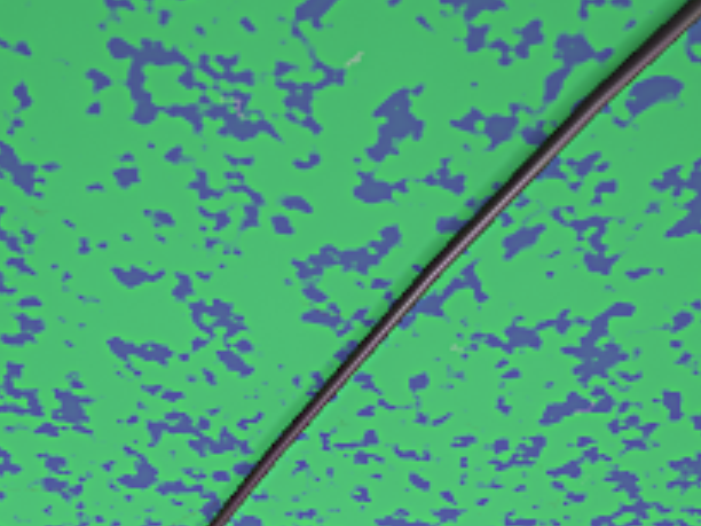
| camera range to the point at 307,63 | 6.7 inches. |
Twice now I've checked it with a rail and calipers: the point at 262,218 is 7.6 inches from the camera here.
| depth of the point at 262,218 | 7.6 inches. |
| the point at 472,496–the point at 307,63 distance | 4.6 inches. |
